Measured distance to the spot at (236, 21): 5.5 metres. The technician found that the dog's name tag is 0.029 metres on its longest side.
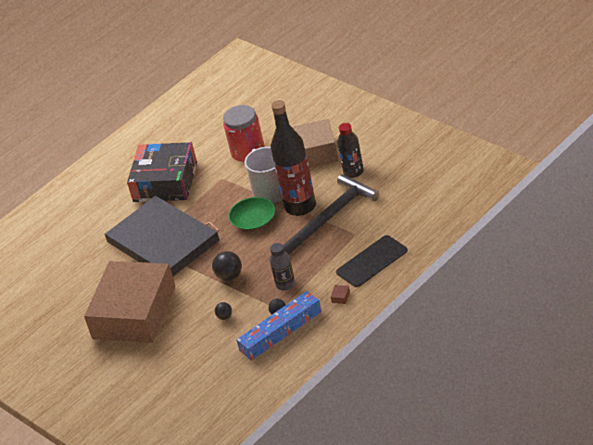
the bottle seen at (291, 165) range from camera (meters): 3.4
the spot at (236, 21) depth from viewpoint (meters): 5.5
